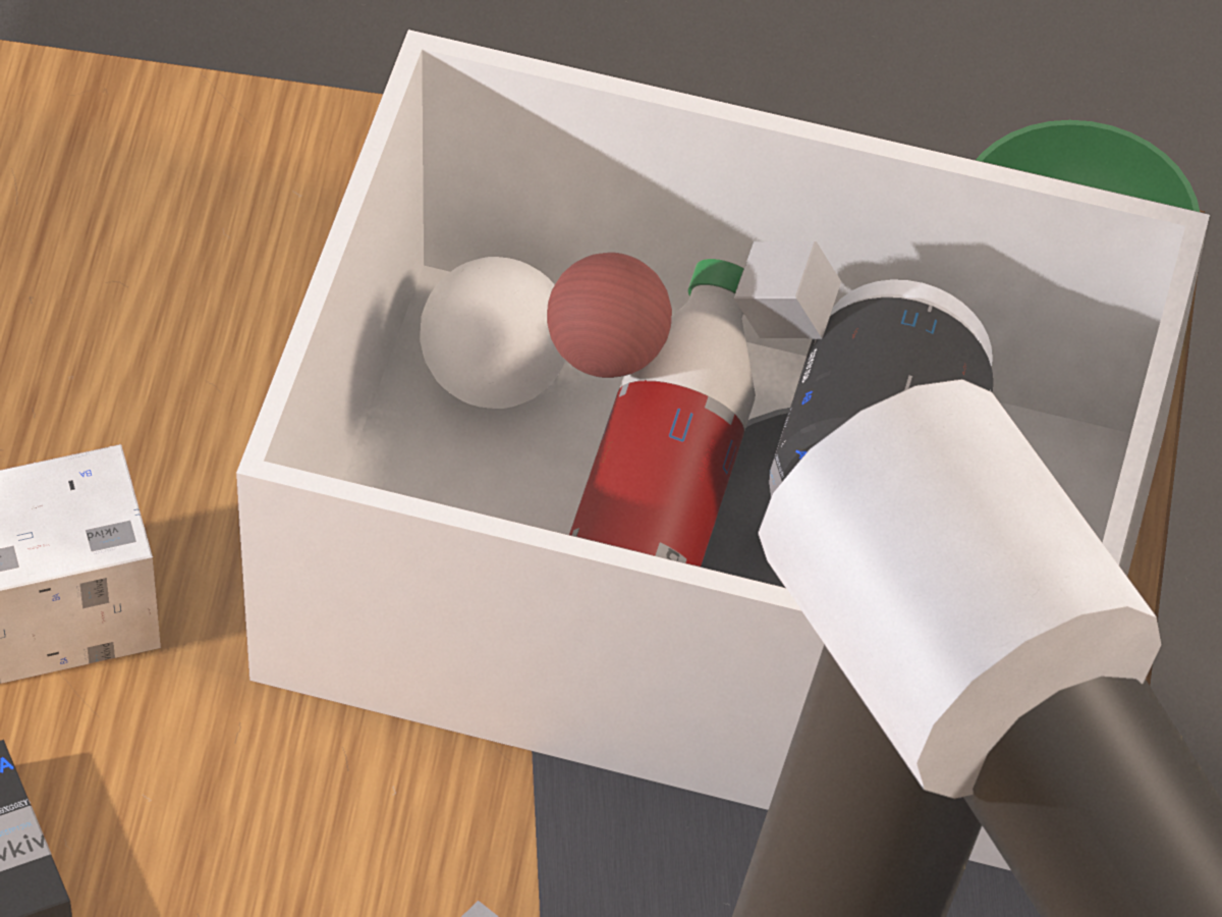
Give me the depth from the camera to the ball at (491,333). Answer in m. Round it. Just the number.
2.3

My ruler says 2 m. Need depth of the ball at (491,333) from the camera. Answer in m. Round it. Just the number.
2

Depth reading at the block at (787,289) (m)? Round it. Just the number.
1.9

